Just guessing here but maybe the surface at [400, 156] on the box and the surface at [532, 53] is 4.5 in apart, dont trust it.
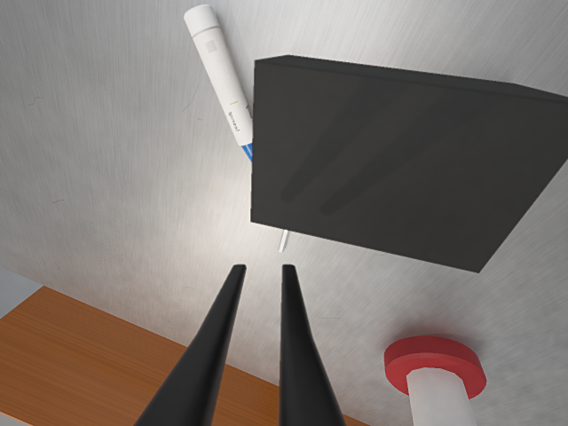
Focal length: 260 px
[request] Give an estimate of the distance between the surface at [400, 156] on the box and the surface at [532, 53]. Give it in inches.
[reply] Looks like 3.7 in.
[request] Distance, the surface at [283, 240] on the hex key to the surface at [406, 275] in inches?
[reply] 4.2 in
